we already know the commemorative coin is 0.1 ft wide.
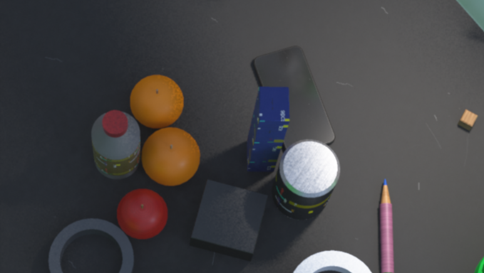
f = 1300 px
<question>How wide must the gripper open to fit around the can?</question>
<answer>About 0.2 ft across.</answer>
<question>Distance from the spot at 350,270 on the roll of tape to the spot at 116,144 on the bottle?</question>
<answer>About 1.1 ft.</answer>
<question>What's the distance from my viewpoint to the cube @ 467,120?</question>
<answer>5.6 ft.</answer>
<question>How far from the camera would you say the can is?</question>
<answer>I'd estimate 5.2 ft.</answer>
